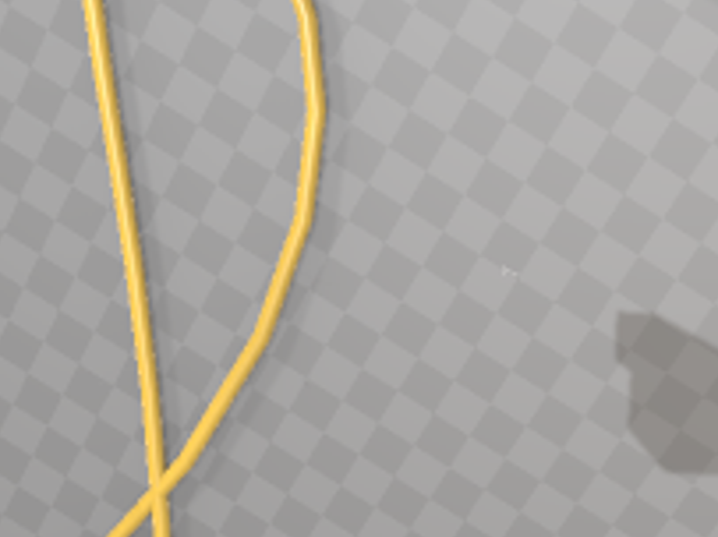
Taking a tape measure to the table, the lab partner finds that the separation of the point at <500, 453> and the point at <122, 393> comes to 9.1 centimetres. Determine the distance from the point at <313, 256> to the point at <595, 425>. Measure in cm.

7.3 centimetres

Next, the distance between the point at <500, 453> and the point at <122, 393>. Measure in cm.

9.1 centimetres

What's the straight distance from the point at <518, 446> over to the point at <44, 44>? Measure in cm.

13.6 centimetres

